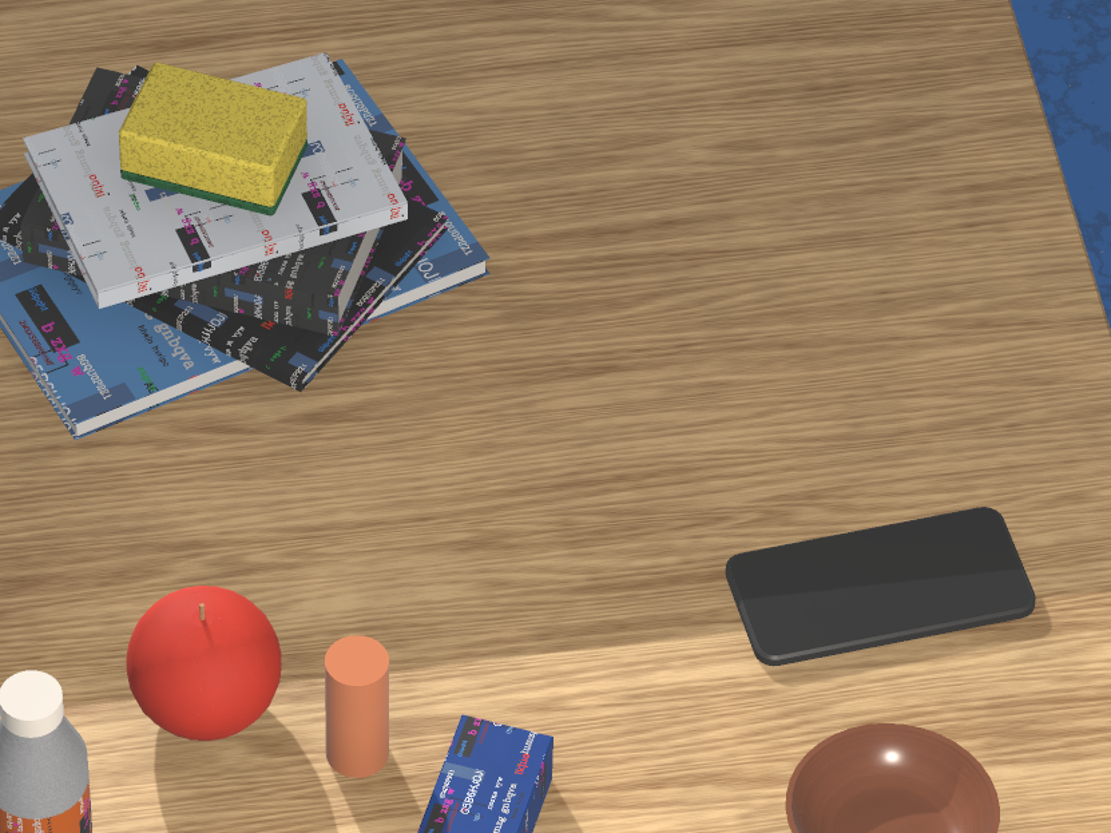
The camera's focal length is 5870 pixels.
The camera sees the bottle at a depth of 2.77 m.
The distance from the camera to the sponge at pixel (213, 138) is 3.07 m.
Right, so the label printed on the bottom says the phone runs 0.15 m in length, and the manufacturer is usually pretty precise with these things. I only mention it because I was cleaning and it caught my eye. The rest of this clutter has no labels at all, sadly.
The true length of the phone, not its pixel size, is 0.15 m.
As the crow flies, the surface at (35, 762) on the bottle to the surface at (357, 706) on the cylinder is 0.19 m.
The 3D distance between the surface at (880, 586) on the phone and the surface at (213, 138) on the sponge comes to 0.43 m.
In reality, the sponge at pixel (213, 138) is 0.07 m wide.
